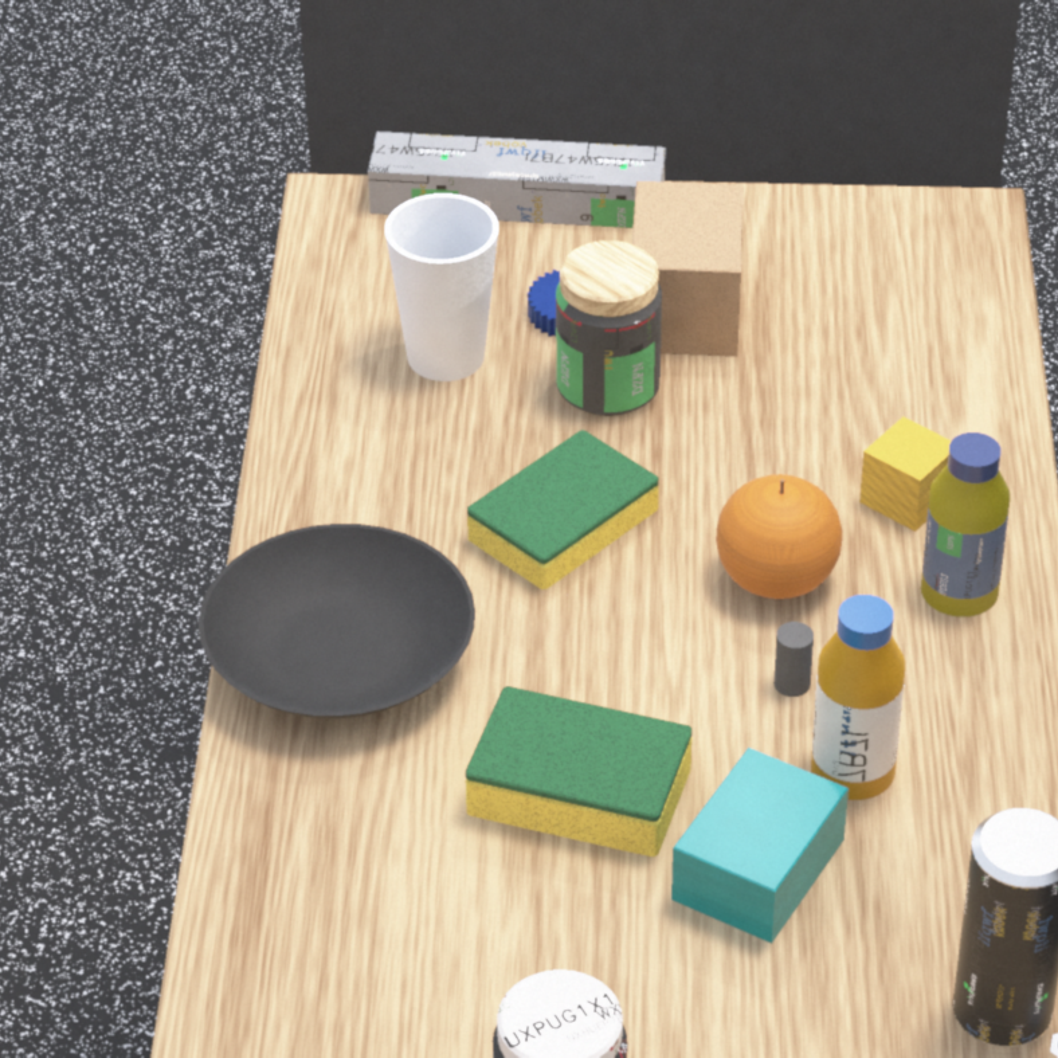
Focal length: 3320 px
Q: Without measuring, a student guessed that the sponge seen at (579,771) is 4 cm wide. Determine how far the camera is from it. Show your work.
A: Real size ~ 7.7 cm
Endpoints: (563, 835), (592, 706)
Apparent size = sqrt((592 - 563)**2 + (835 - 706)**2) = 132 px
Distance = focal length * real size / apparent size = 3320 * 7.7 / 132 = 193.7 cm
